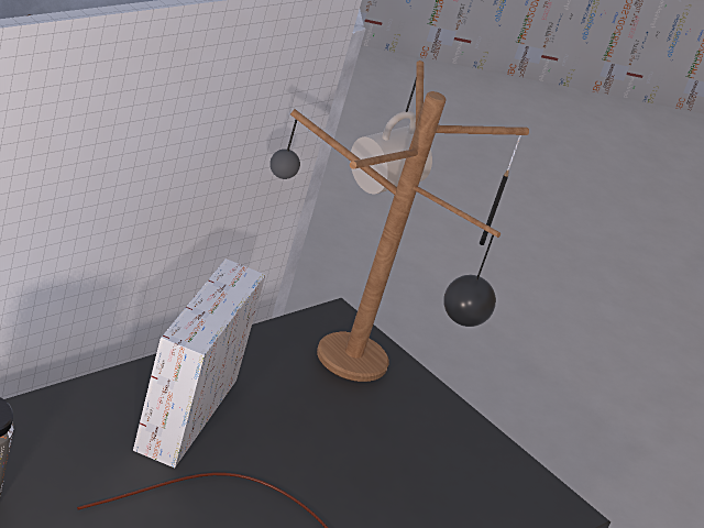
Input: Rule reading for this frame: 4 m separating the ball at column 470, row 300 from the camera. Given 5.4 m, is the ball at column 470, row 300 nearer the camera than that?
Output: yes
